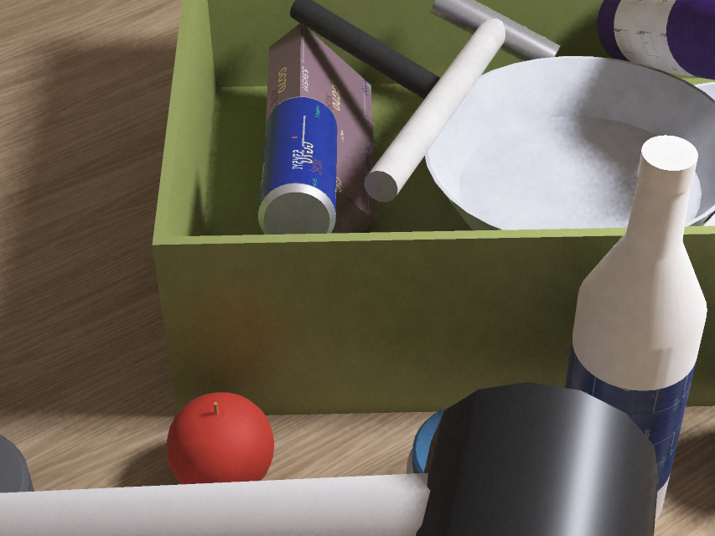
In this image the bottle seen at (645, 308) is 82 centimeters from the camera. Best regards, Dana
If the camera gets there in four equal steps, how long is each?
Going by the figure you gave, it's 20.5 centimeters.
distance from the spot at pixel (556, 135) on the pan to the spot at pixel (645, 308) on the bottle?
It comes to 37.1 centimeters.
